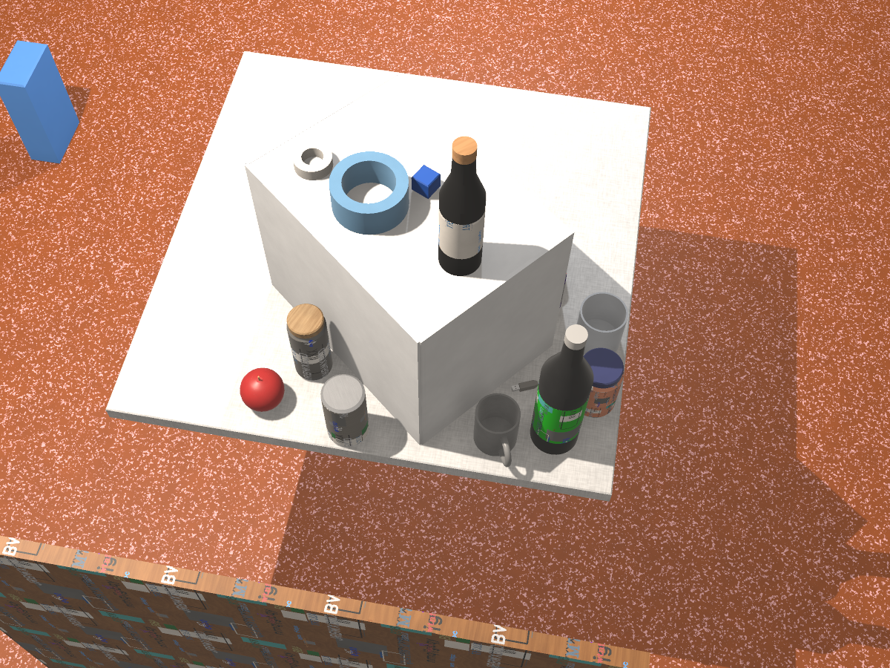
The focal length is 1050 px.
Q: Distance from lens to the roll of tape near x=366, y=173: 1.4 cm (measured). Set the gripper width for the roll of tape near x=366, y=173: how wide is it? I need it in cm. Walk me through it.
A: 1.4 cm can't be right, so I'll go by the picture.
Depth ≈ 144.5 cm
Edges: (330, 192), (409, 192)
Span in pixels = 409 − 330 = 79 px
Physical span = depth × span in pixels ÷ focal length = 144.5 × 79 ÷ 1050 = 10.9 cm
